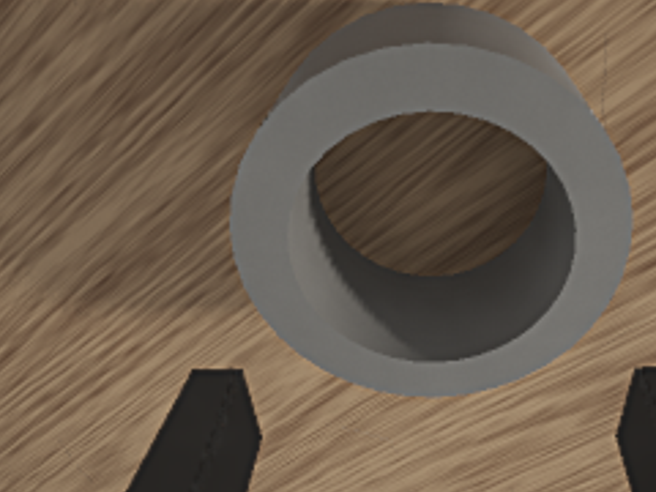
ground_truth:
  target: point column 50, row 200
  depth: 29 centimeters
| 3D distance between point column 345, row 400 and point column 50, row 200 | 17 centimeters. |
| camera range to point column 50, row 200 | 29 centimeters. |
